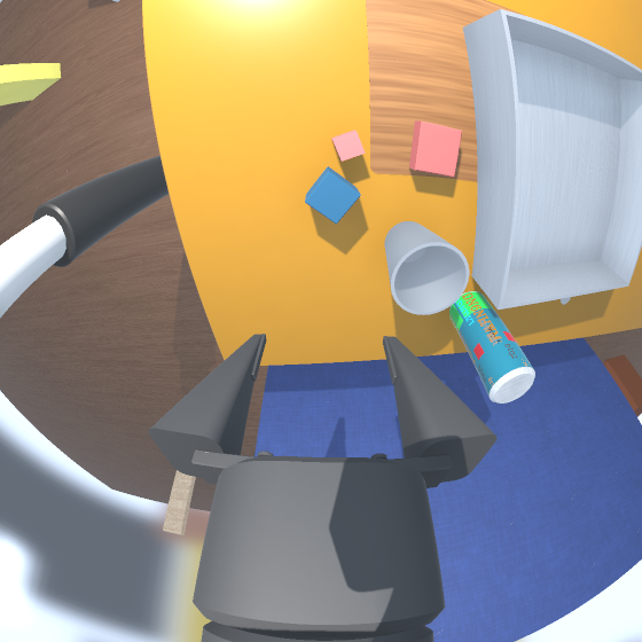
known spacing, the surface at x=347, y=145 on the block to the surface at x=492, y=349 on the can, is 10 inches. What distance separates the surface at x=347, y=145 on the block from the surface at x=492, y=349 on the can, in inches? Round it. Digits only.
10

